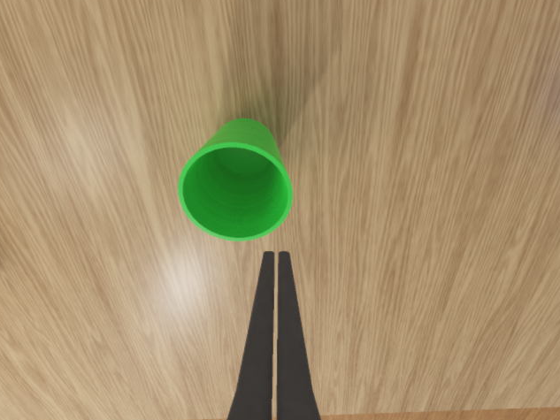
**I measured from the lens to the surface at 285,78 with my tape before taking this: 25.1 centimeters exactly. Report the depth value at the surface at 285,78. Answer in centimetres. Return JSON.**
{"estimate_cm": 25.1}

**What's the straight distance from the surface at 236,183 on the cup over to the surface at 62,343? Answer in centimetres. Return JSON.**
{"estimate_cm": 33.3}

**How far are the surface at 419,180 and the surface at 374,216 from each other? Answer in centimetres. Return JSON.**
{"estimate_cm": 5.2}

